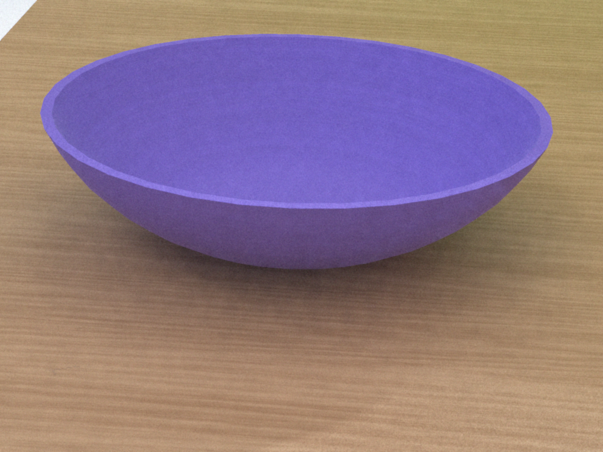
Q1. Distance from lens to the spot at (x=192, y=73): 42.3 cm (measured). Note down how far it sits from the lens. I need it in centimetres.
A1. 42.3 cm

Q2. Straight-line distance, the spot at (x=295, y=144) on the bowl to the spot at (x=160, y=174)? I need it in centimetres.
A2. 4.5 cm

